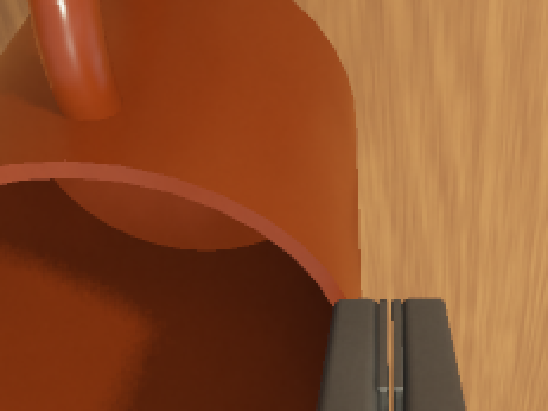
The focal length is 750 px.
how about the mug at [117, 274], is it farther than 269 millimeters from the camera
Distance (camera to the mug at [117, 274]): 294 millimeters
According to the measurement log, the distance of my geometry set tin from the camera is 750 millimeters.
yes
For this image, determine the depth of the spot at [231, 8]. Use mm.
approx. 225 millimeters
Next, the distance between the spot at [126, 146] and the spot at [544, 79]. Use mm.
approx. 164 millimeters
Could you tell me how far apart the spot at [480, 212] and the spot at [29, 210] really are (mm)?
approx. 170 millimeters
